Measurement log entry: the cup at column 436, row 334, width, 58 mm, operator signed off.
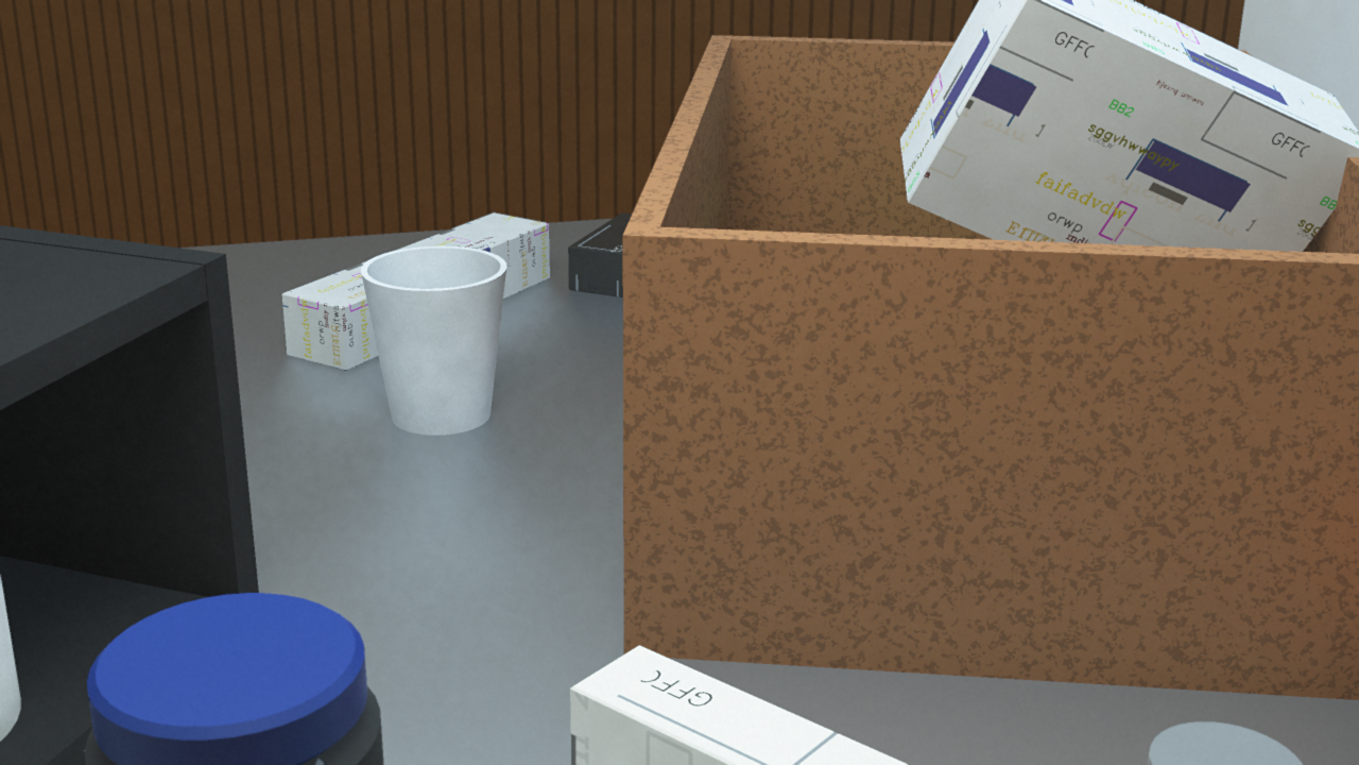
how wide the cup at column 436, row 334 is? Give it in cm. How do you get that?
Real span ≈ 5.8 cm, as given
There's nothing to calculate: the width is 5.8 cm.
